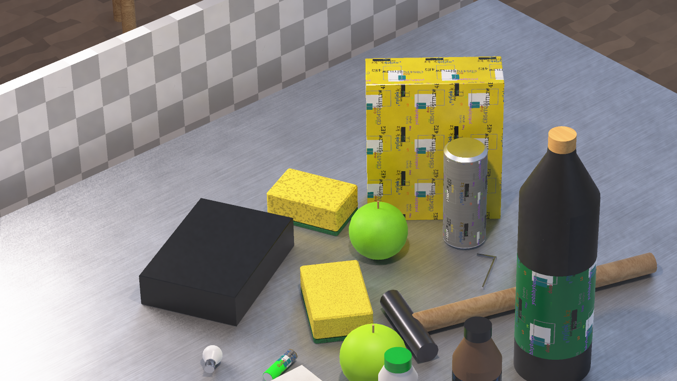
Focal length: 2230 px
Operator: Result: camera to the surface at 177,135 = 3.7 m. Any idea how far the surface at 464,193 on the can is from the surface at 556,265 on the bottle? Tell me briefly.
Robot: I get 0.36 m.
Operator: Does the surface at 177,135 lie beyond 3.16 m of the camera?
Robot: Yes
